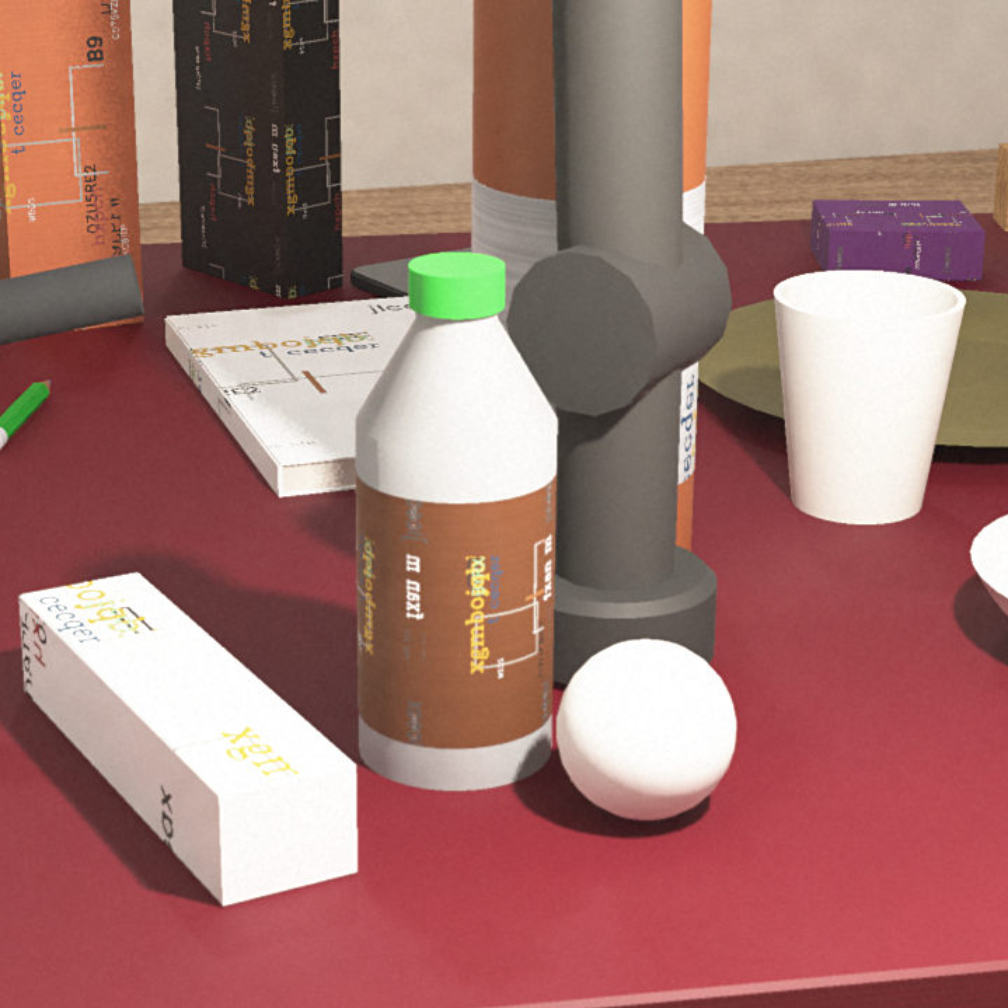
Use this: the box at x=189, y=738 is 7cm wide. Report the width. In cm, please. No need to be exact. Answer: 7cm
